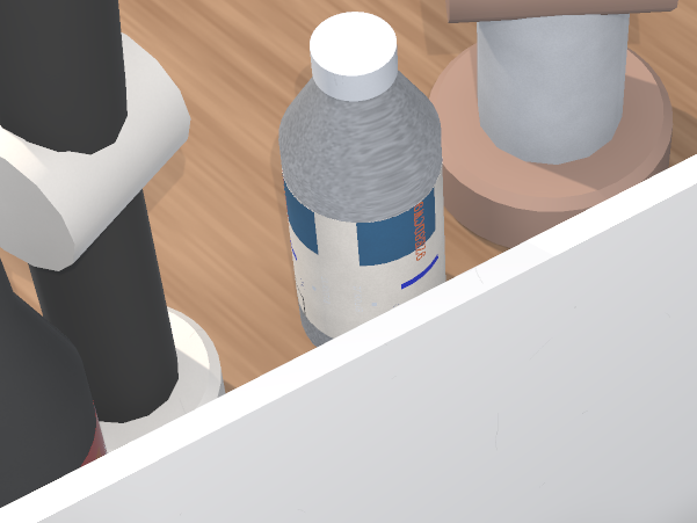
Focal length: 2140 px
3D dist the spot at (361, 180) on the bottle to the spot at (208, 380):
103 mm
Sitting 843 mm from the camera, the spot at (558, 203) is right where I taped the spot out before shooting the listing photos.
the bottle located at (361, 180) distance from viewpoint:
753 mm
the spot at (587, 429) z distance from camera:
679 mm
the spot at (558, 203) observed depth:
843 mm
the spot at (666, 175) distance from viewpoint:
609 mm
